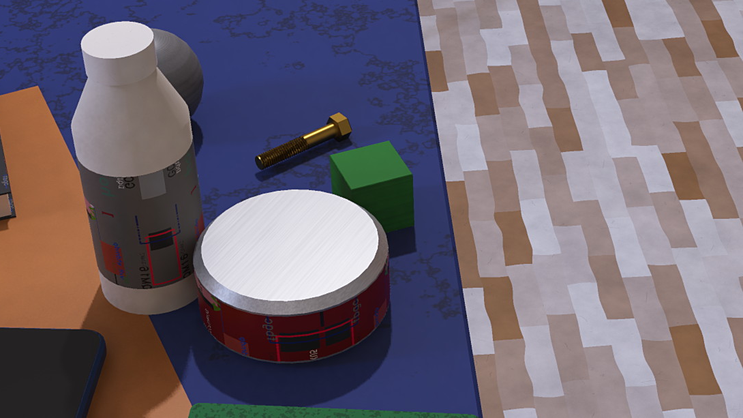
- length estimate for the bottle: 13 centimeters
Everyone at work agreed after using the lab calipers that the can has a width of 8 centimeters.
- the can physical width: 8 centimeters
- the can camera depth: 58 centimeters
